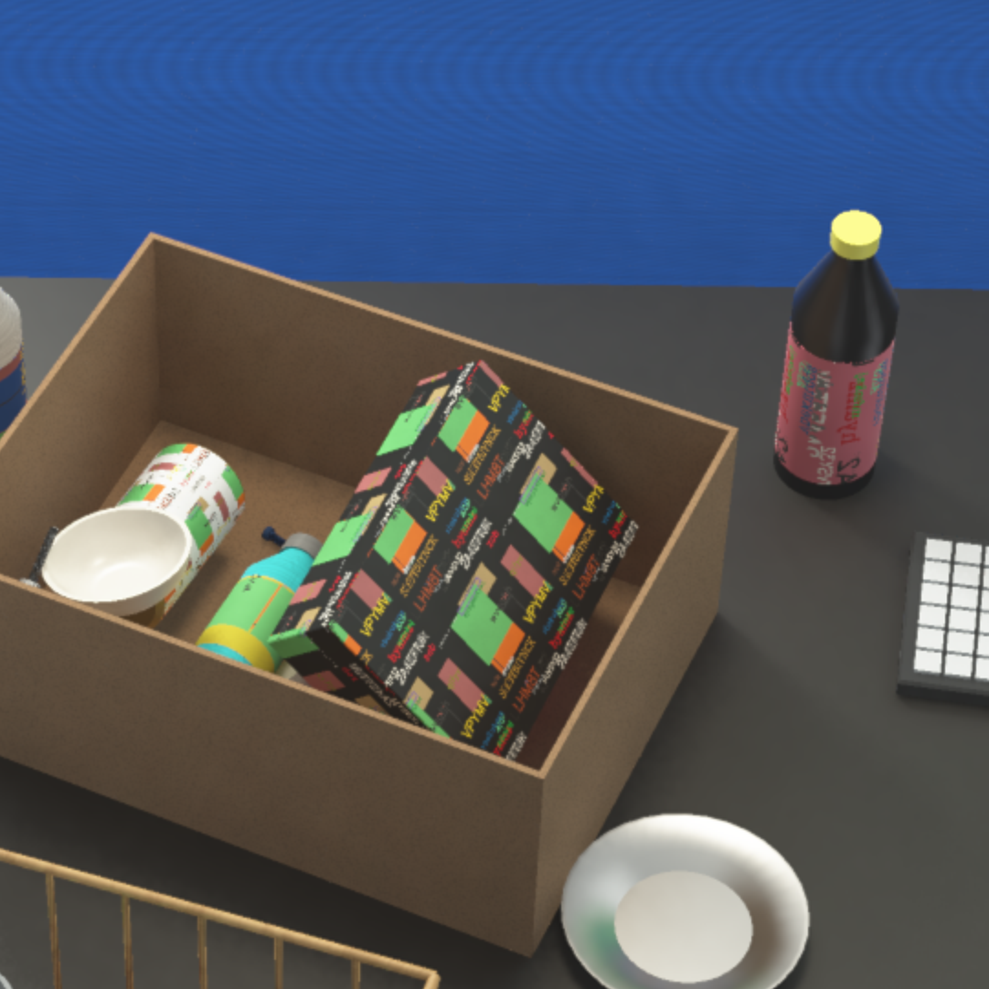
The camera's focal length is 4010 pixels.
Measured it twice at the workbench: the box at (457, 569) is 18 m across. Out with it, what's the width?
About 0.16 m, going by the photo. Is 18 m a typo?
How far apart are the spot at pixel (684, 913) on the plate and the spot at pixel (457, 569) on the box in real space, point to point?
0.25 m.
